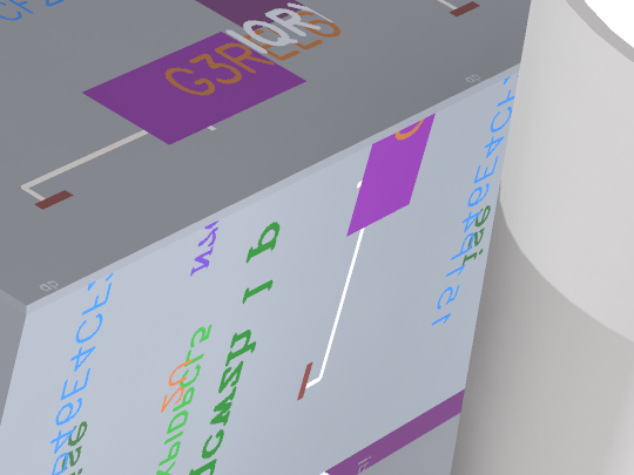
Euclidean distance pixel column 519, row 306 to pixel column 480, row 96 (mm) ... 49
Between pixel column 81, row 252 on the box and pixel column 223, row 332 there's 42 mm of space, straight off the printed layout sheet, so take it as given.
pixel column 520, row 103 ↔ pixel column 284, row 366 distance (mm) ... 59
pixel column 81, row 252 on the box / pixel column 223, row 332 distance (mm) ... 42
